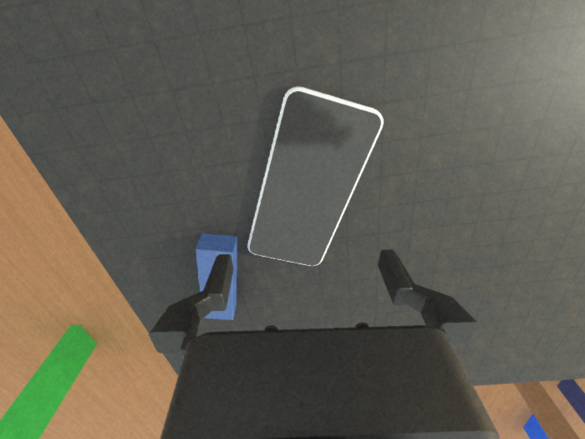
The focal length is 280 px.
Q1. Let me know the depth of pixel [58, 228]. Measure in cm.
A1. approximately 133 cm

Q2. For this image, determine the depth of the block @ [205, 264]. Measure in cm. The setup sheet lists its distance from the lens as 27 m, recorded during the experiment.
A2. I think there's been a mix-up: it looks like 27 cm, not 27 m.

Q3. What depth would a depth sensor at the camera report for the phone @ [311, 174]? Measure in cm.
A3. approximately 23 cm

